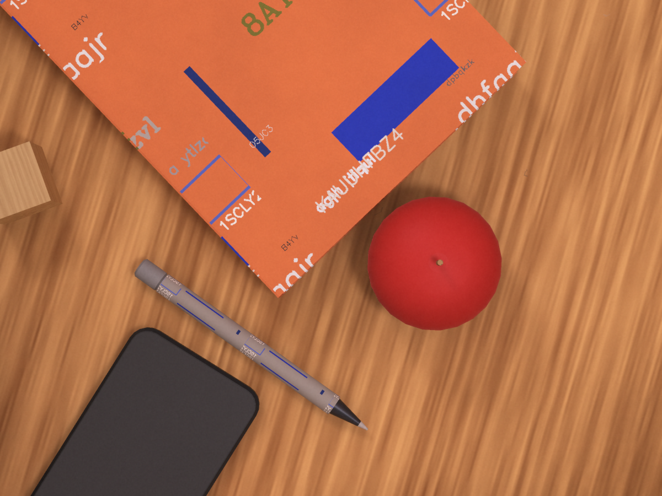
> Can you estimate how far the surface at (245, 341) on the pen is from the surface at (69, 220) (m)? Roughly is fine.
0.11 metres
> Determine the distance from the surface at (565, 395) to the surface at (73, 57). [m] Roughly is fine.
0.29 metres
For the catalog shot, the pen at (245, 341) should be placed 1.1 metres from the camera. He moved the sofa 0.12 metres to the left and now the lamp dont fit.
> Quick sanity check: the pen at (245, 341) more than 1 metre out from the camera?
No
